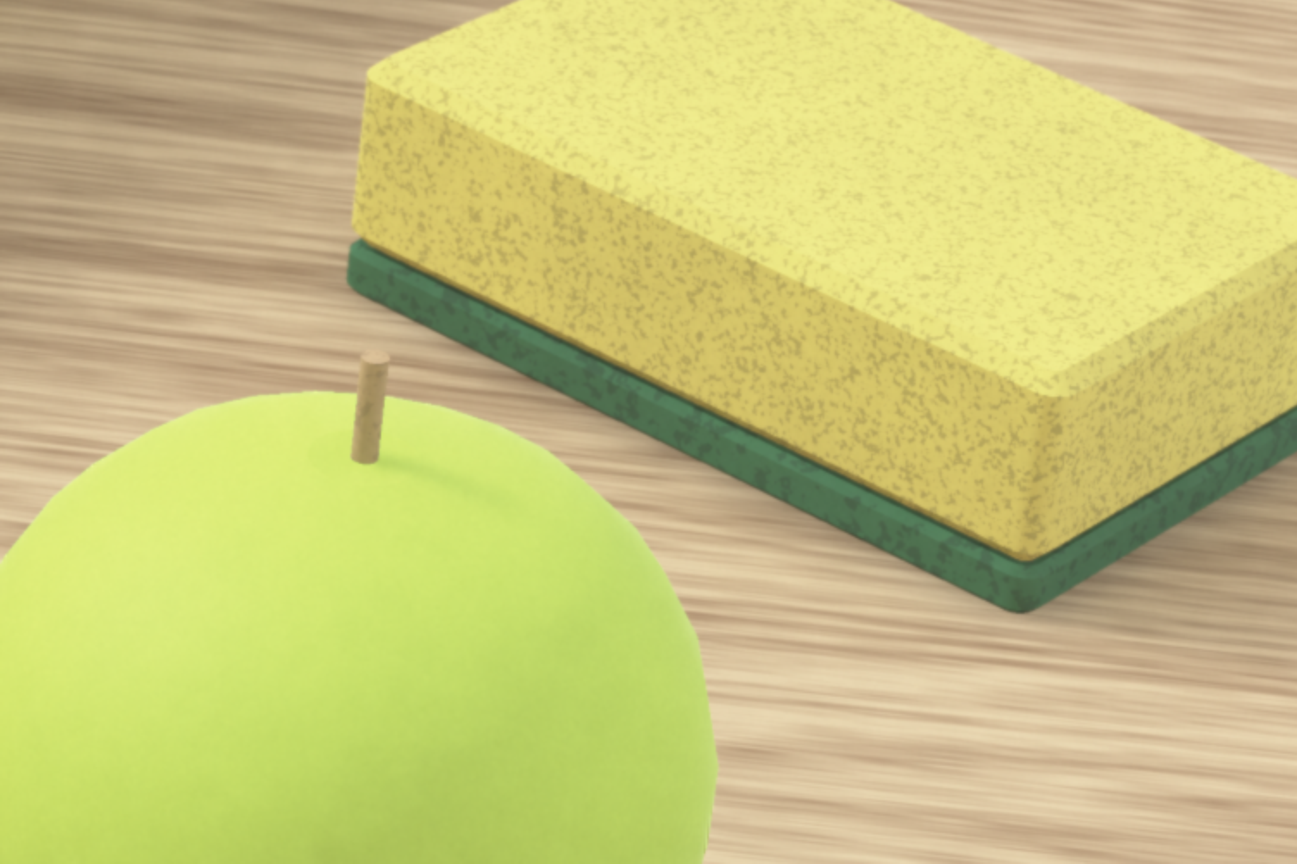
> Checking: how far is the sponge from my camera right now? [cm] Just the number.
66.9
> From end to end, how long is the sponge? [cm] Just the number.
11.1
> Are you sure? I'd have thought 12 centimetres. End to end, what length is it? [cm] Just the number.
11.1
